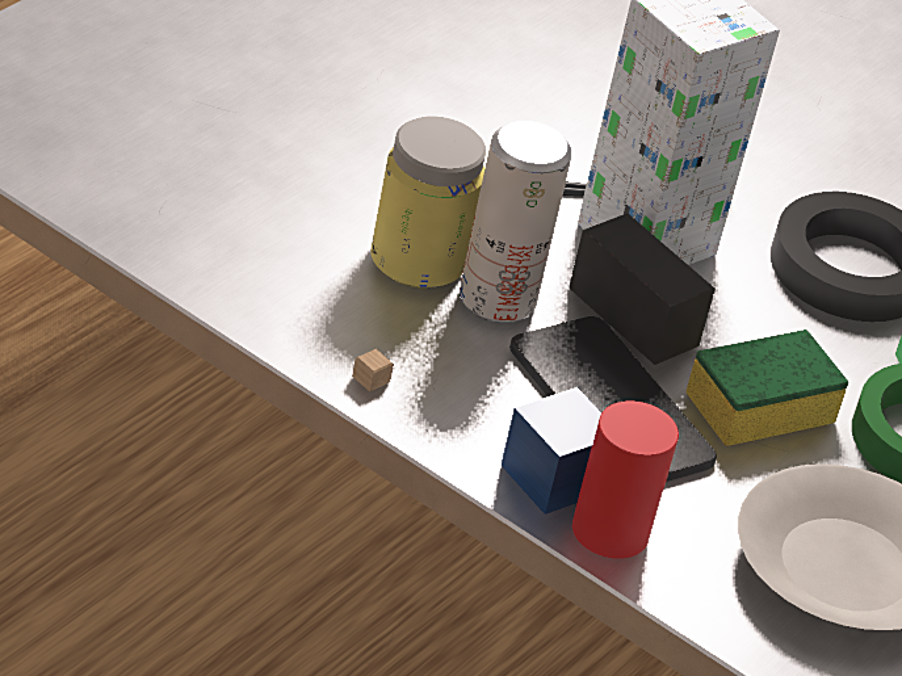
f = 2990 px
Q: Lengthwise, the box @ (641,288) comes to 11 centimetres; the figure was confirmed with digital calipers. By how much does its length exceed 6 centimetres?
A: 5 centimetres
